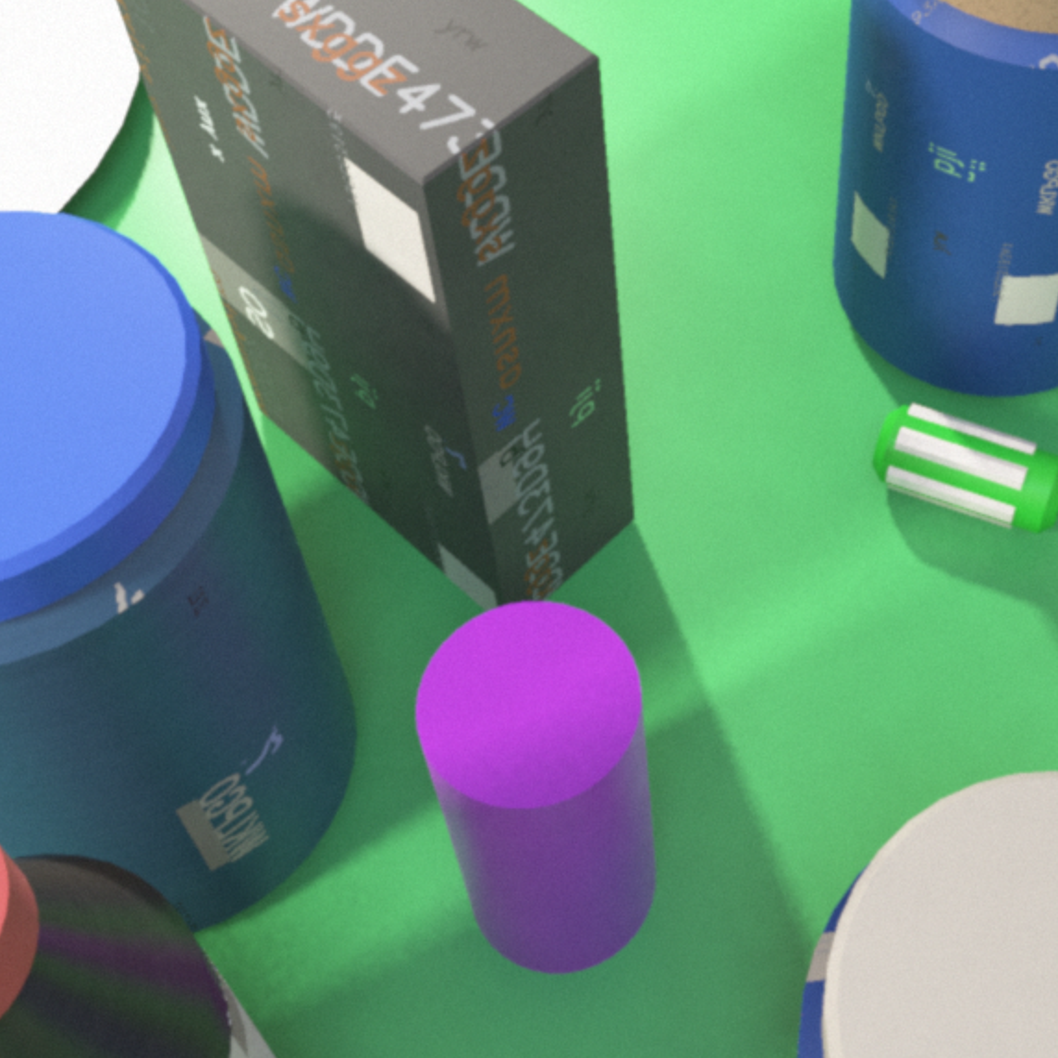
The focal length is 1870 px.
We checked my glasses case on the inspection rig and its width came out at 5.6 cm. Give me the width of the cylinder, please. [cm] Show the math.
Depth: about 34.0 cm
Endpoints: (437, 796), (647, 778)
Size in pixels = sqrt((647 - 437)^2 + (796 - 778)^2) = 211 px
Actual size = depth * size in pixels / focal length = 34.0 * 211 / 1870 = 3.8 cm
